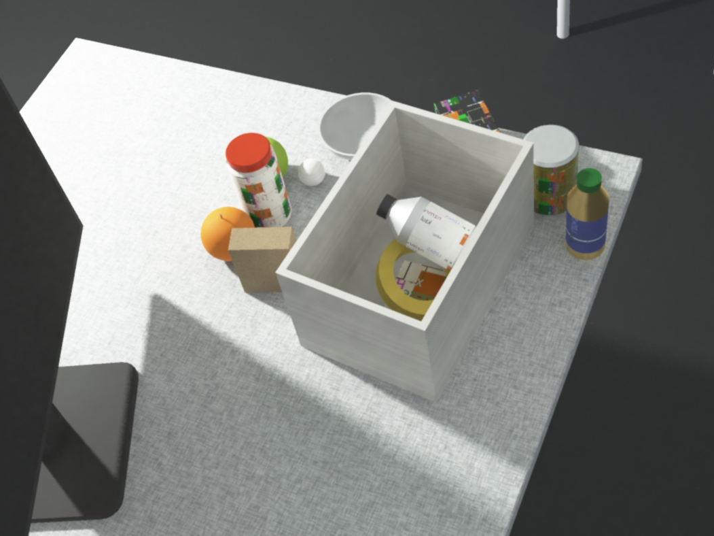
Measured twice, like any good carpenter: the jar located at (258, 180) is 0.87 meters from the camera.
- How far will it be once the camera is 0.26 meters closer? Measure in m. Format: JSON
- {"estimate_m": 0.61}
